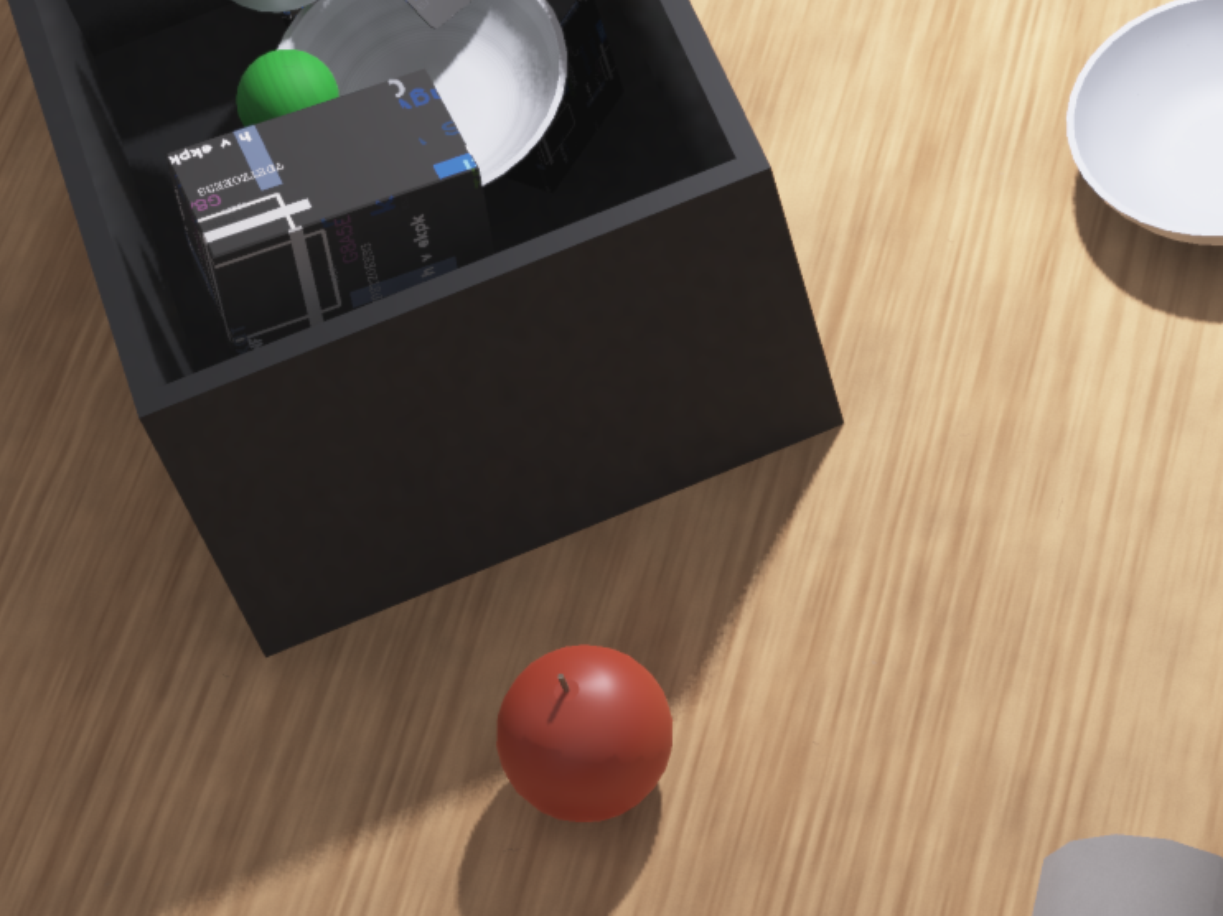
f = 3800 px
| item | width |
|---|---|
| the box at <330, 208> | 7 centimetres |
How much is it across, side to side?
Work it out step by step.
Actual size = 7.0 cm (as stated)
Answer: 7.0 cm
